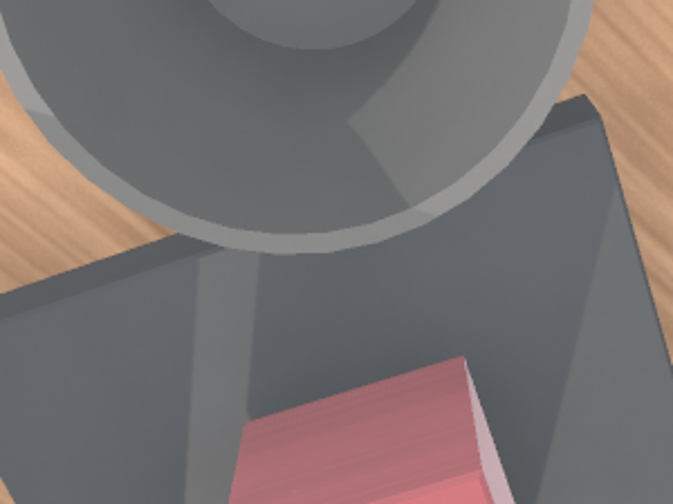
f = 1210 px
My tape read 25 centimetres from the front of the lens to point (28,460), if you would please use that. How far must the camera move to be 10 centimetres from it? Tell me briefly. Going by the figure you gave, it's 15 centimetres.
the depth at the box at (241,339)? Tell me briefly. 24 centimetres from the camera.
